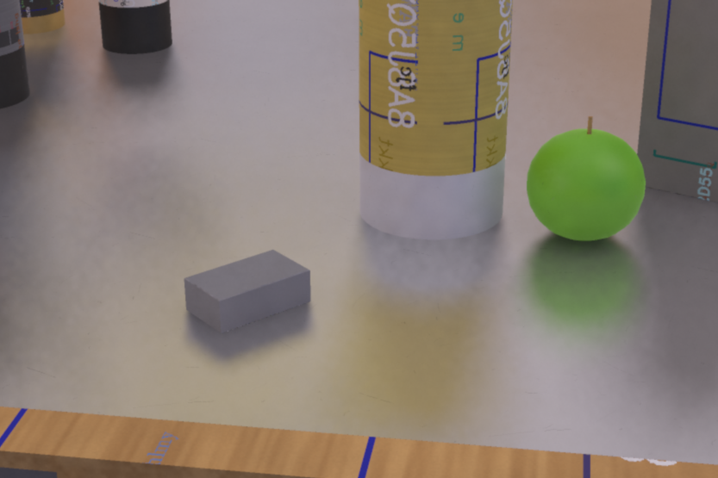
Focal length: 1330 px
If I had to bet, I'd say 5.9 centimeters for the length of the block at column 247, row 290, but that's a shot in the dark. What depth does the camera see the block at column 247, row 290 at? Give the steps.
Actual size ≈ 6.7 cm
Edges: (187, 310), (310, 271)
Size in pixels = √((310 - 187)² + (310 - 271)²) = 129 px
Depth = focal length × actual size / size in pixels = 1330 × 6.7 / 129 = 69.1 cm
